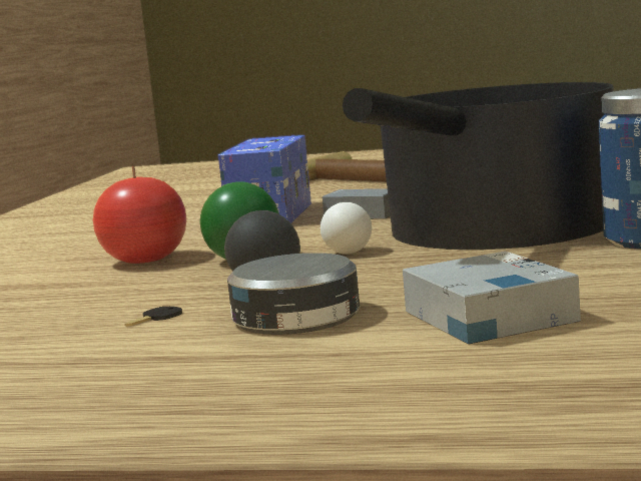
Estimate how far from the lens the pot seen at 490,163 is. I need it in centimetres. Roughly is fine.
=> 85
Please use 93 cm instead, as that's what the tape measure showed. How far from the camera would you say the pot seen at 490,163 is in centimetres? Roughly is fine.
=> 93
